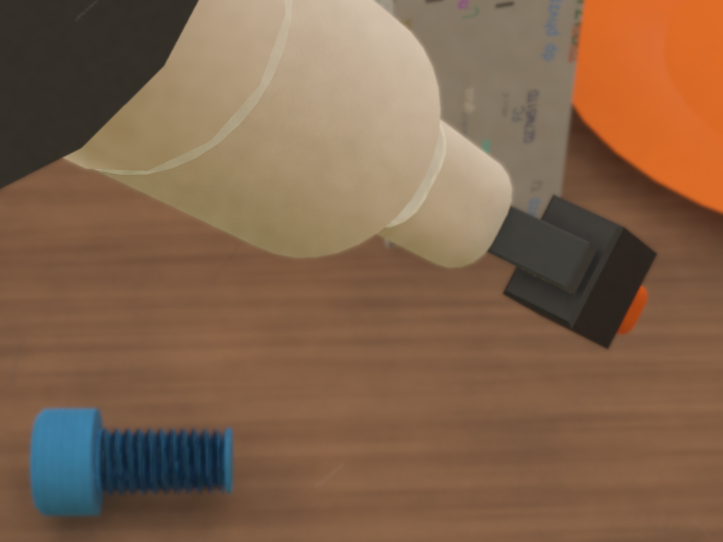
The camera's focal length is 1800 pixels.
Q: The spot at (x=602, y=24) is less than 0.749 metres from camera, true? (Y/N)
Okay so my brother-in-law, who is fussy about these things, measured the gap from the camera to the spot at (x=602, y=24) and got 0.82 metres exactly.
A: N.
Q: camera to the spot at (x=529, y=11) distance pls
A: Roughly 0.669 metres.
